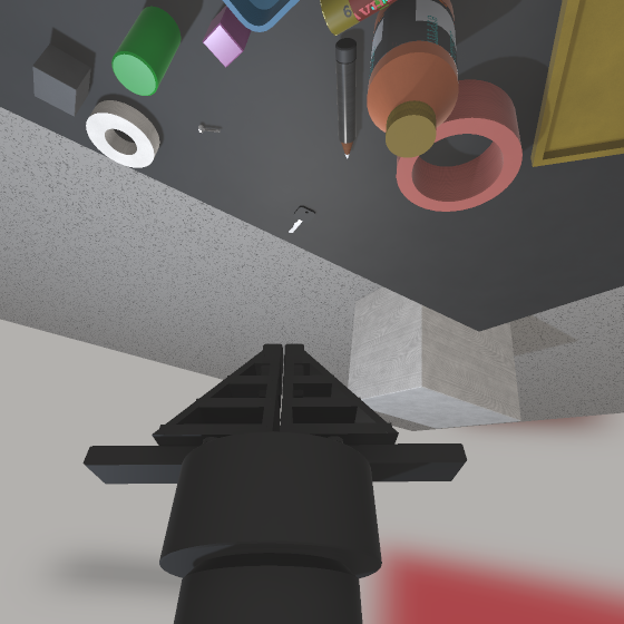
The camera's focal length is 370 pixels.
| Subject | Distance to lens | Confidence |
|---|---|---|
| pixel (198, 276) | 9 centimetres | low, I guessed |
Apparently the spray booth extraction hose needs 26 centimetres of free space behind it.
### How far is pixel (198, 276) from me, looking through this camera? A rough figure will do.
About 242 centimetres

